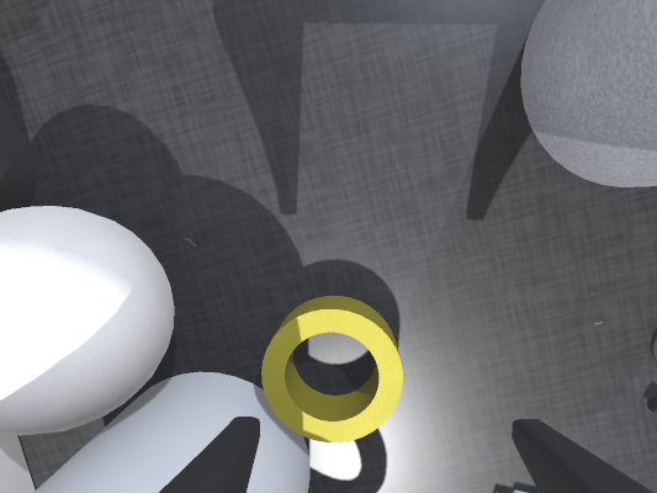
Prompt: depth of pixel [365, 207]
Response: 14.9 cm.

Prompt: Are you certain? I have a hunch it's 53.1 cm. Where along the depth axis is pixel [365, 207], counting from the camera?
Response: 14.9 cm.

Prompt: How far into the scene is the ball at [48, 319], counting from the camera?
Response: 9.8 cm.

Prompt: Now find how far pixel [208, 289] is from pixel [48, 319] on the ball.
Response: 6.3 cm.

